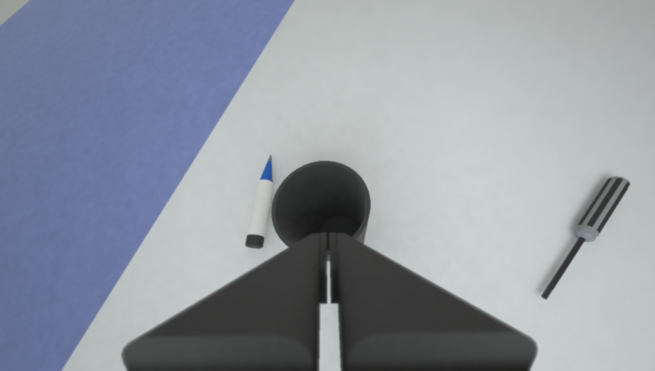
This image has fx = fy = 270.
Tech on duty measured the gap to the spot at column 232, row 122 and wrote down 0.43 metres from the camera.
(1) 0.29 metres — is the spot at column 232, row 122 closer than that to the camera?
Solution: no
